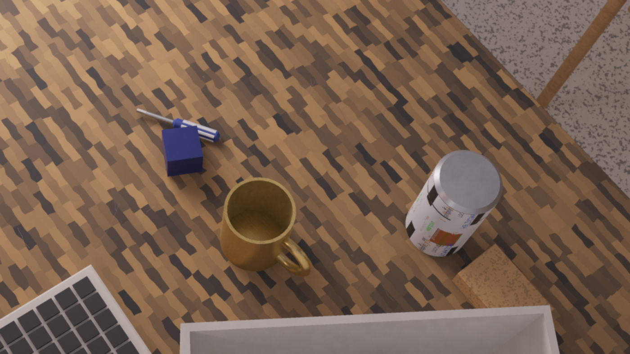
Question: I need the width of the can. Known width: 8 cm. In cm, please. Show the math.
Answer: Real size = 8.0 cm, as given
So the width is 8.0 cm.
